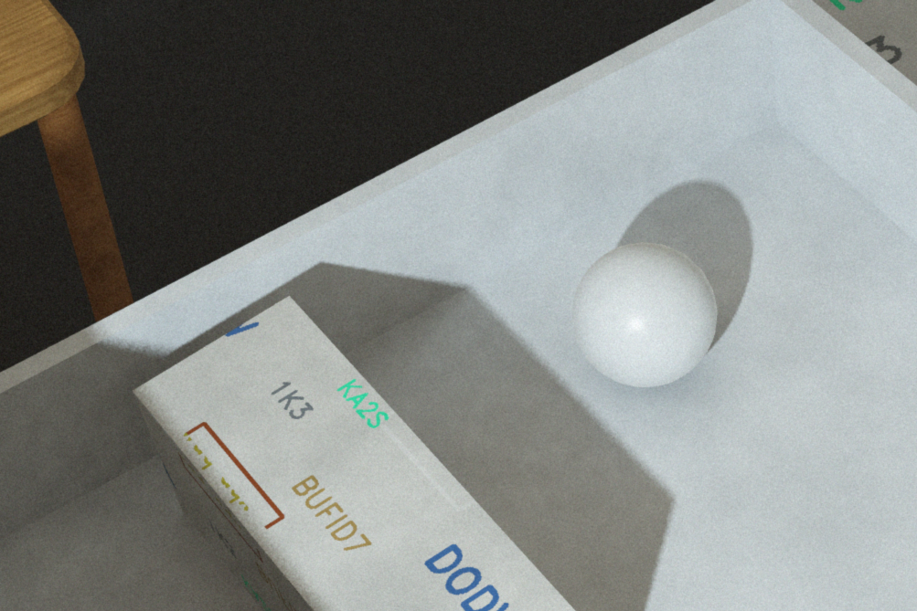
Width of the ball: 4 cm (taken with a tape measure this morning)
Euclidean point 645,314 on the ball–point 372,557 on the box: 12.1 cm
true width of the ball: 4 cm
